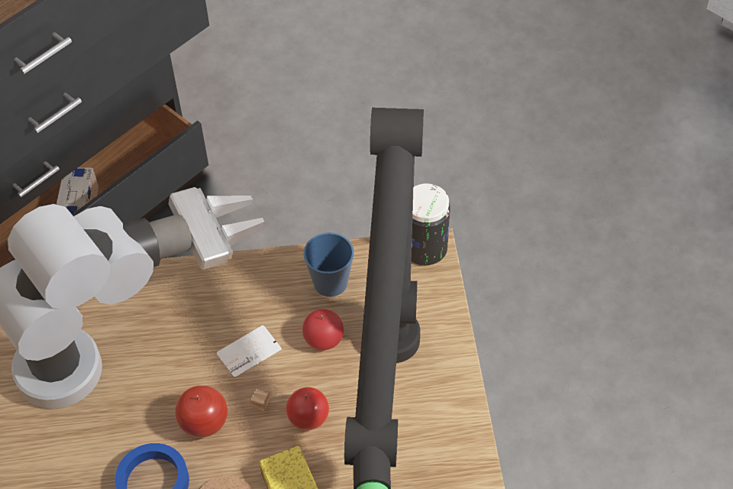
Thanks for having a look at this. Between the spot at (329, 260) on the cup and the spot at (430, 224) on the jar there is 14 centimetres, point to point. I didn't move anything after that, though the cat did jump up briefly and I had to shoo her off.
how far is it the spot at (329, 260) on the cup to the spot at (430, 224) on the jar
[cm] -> It comes to 14 centimetres.
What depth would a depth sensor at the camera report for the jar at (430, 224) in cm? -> 146 centimetres.
